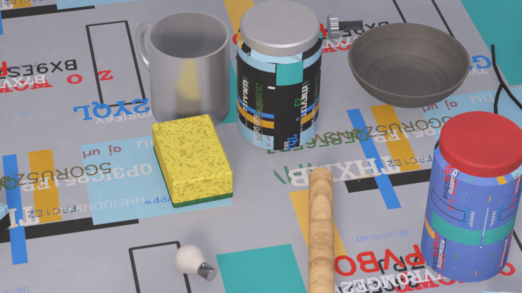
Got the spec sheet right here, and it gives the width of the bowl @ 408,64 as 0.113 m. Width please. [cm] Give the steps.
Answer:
True span = 11.3 cm (from the question)
No estimate is needed, so the answer is 11.3 cm.
